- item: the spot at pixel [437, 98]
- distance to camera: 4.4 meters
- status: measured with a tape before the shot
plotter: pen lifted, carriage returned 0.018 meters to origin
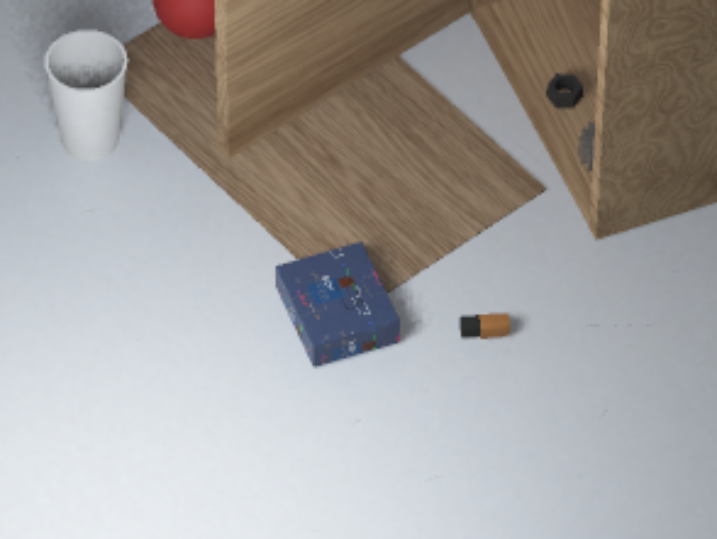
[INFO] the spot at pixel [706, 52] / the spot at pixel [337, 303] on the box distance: 0.3 meters
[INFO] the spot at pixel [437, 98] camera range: 4.4 meters
